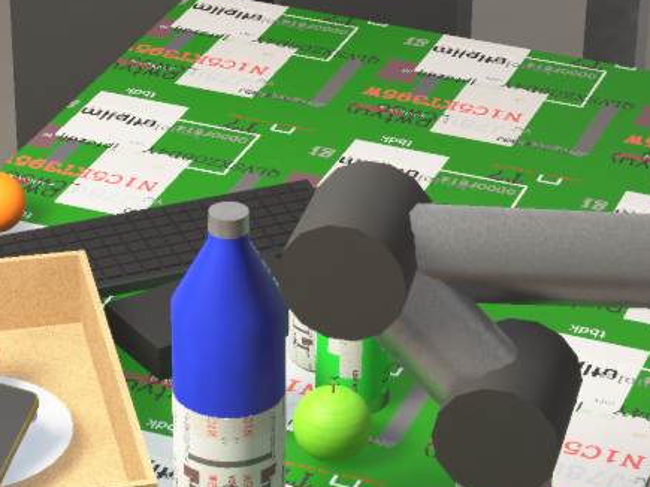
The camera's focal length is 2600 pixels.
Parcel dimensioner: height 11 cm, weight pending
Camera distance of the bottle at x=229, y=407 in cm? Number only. 197
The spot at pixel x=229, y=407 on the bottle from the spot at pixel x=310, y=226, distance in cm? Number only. 20
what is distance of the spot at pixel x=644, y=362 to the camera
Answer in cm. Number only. 235
